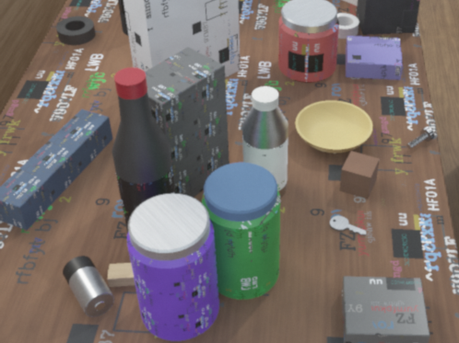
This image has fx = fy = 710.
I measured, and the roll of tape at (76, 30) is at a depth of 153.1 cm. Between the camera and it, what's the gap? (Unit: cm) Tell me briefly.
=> Based on your figure, 153.1 centimeters.
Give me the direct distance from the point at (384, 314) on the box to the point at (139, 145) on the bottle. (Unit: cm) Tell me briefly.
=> I get 40.9 centimeters.
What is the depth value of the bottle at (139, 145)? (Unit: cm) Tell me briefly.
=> The depth is 96.2 centimeters.
